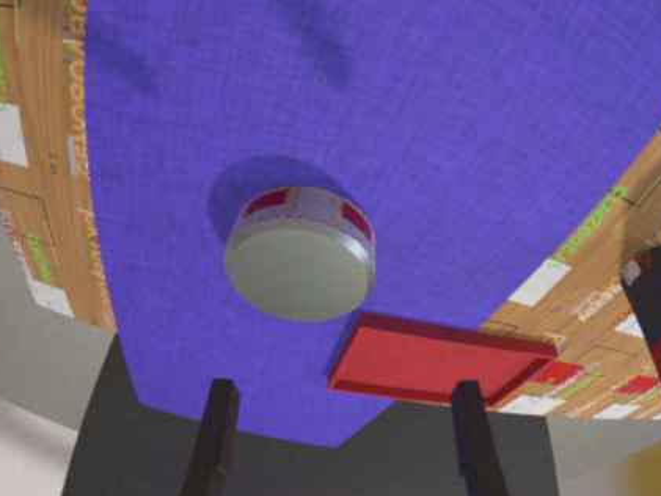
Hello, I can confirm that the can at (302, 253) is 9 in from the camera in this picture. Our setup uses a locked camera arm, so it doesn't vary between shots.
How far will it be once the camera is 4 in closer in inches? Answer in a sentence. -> It works out to 5 in.
